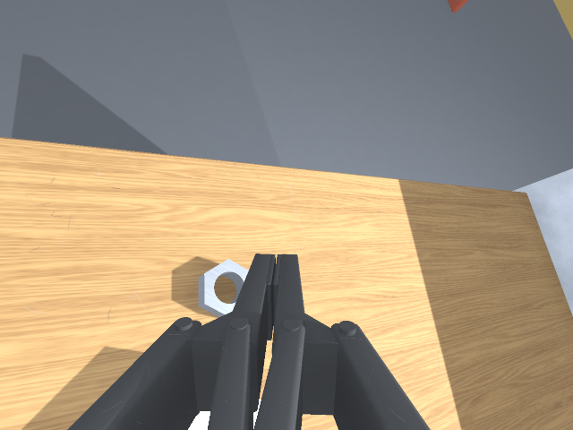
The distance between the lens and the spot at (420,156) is 1.667m.
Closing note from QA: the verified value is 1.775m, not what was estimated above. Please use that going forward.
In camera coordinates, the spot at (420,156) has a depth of 1.775m.
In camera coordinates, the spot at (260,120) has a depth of 1.349m.
